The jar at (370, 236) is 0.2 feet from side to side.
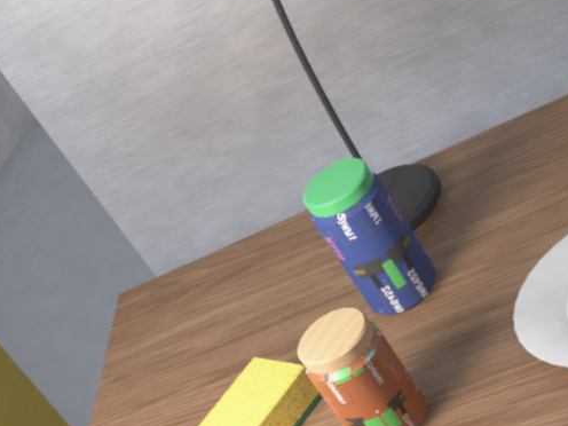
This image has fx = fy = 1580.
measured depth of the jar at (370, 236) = 4 feet
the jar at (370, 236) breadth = 0.2 feet
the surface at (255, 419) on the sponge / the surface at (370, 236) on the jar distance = 0.6 feet
